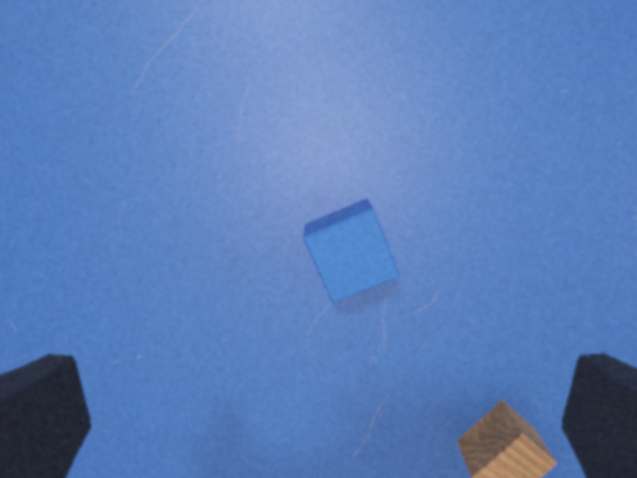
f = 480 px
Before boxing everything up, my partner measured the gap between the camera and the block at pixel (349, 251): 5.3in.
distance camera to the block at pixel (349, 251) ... 5.3in
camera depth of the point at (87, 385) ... 6.7in
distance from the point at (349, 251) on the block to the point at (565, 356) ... 4in
